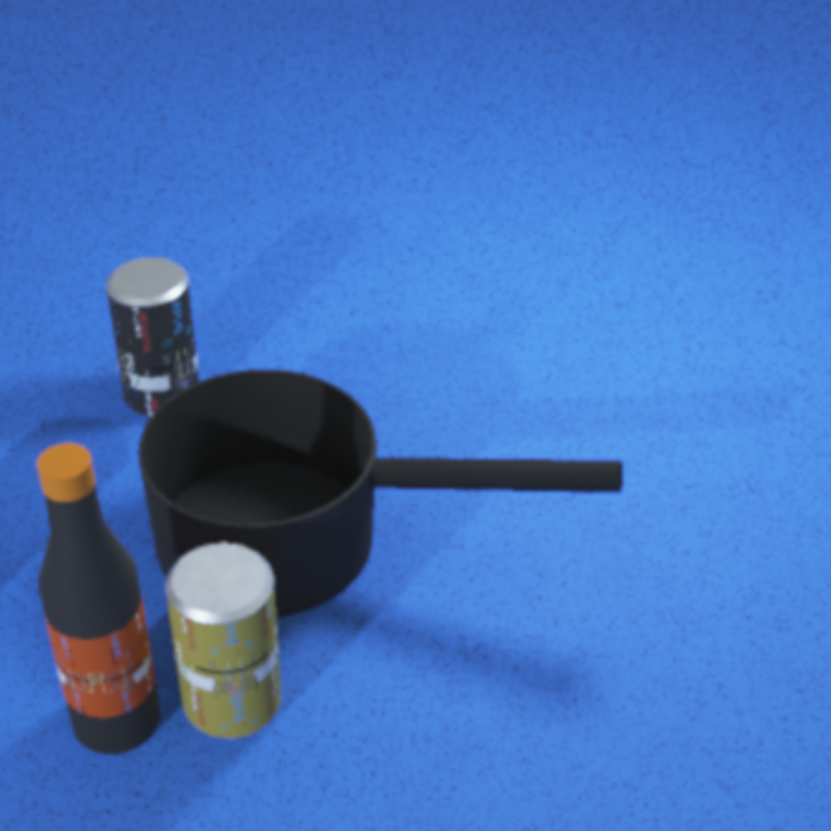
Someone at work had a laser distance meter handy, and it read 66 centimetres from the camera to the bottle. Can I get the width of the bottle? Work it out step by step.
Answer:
Depth = 66.0 cm (your figure)
Endpoints: (44, 607), (140, 590)
Apparent size = sqrt((140 - 44)^2 + (607 - 590)^2) = 97 px
Focal length: about 1340 px
Actual size = depth * apparent size / focal length = 66.0 * 97 / 1340 = 4.8 cm
